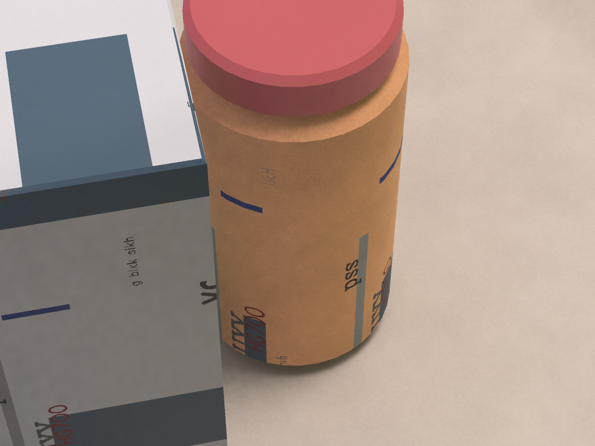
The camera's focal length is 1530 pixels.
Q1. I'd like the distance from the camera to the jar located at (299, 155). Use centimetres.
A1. The camera is 39 centimeters from the jar located at (299, 155).

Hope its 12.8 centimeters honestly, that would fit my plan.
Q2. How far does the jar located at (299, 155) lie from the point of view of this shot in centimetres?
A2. I'd estimate 39 centimeters.

